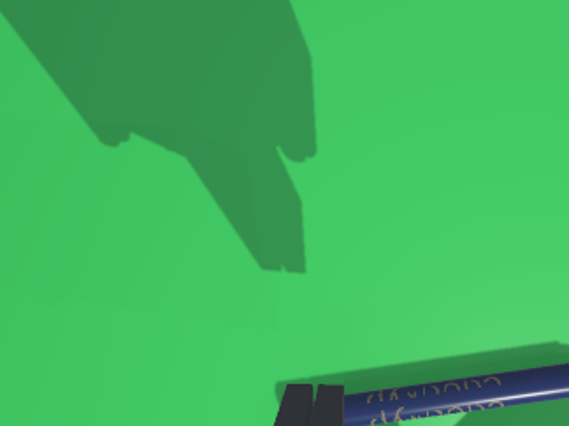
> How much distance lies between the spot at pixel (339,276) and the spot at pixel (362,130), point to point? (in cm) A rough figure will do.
4 cm
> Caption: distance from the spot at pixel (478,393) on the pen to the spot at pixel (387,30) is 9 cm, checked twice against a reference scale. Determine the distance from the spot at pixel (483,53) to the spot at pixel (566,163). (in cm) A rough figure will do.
3 cm
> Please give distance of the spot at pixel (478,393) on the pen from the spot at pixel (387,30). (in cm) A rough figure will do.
9 cm
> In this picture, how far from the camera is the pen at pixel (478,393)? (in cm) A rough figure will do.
12 cm
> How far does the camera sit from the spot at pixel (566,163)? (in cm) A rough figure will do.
12 cm
